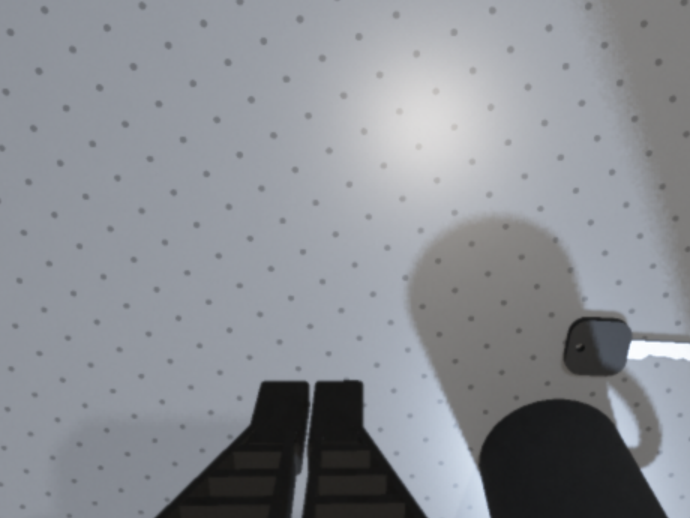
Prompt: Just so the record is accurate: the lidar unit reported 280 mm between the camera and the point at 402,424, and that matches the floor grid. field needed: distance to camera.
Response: 280 mm

